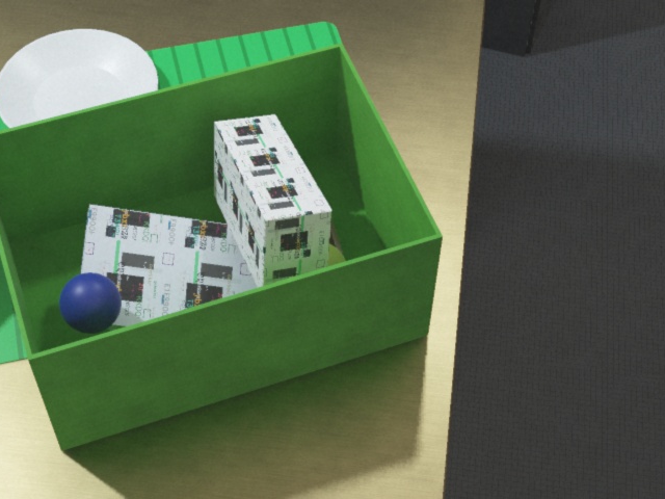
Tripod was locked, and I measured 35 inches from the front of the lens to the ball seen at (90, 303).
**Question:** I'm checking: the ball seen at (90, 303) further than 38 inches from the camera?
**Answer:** no

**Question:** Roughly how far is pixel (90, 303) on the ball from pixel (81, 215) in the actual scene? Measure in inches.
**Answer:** 7

